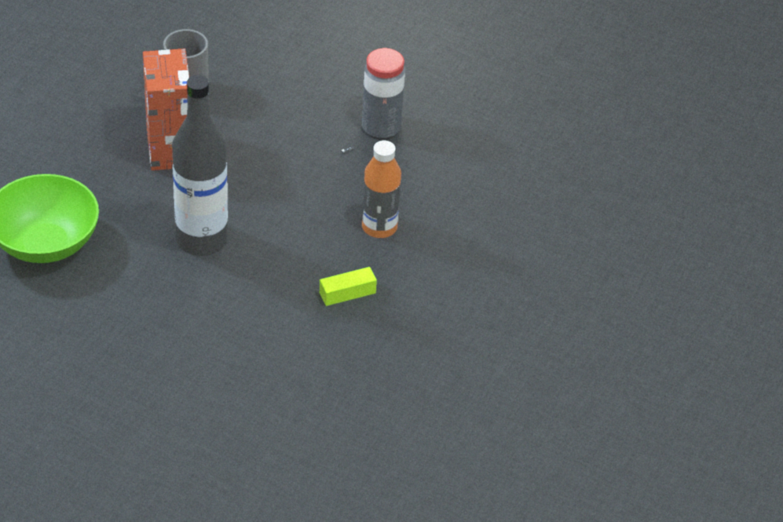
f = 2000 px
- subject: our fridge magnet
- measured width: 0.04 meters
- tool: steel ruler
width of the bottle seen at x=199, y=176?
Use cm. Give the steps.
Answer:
Depth ≈ 278.8 cm
Endpoints: (173, 165), (226, 164)
Span in the image = √((226 − 173)² + (165 − 164)²) = 53 px
Actual span = depth × span in the image / focal length = 278.8 × 53 / 2000 = 7.4 cm
